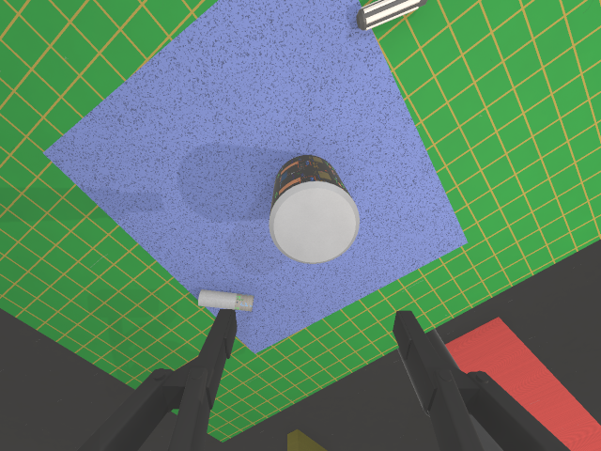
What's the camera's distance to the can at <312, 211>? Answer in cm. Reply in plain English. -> In camera coordinates, the can at <312, 211> has a depth of 22 cm.
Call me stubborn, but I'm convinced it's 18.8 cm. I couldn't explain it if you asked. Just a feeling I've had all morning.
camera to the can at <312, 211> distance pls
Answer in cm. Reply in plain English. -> The can at <312, 211> is at a depth of 22 cm.
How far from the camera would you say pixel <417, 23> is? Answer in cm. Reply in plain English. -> Relative to the camera, pixel <417, 23> sits at a depth of 26.3 cm.
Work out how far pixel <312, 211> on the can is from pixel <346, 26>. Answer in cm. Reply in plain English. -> Between pixel <312, 211> on the can and pixel <346, 26>, the distance is 18.2 cm.
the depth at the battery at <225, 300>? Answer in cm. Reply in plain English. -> Measured from the camera, the battery at <225, 300> is 36.8 cm away.
